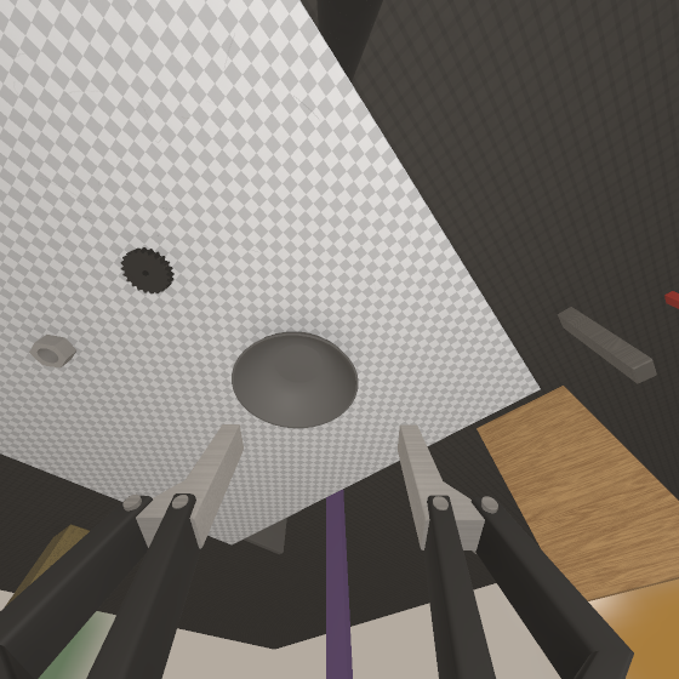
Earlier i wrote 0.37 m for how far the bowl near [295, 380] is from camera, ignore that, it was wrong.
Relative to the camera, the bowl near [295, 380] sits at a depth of 0.45 m.
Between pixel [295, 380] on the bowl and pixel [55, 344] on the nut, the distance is 0.32 m.
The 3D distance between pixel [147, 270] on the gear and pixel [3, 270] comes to 0.18 m.
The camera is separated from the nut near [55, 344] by 0.39 m.
